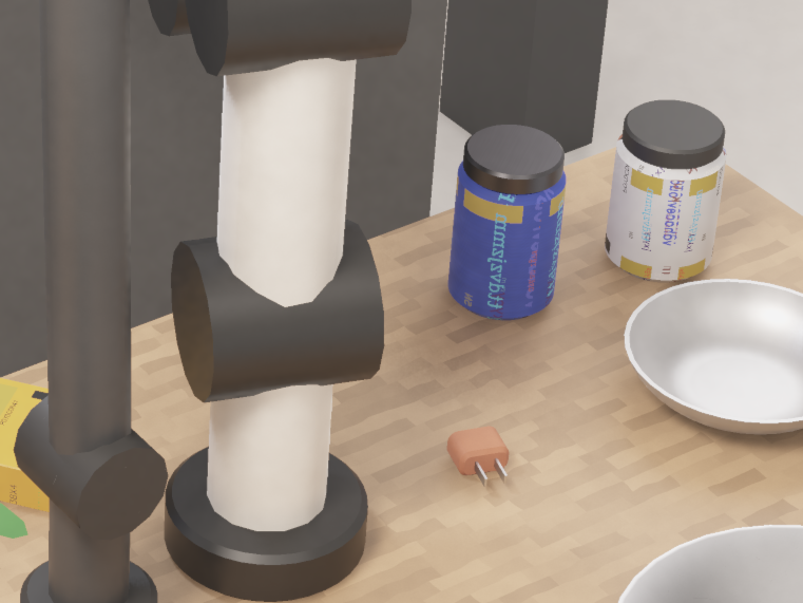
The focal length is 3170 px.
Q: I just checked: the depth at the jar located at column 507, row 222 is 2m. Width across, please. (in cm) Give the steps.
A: Distance from the camera ≈ 200.0 cm (as stated)
Edges: (454, 217), (560, 227)
Size in the image = √((560 − 454)² + (227 − 217)²) = 106 px
Real size = distance from the camera × size in the image / focal length = 200.0 × 106 / 3170 = 6.7 cm
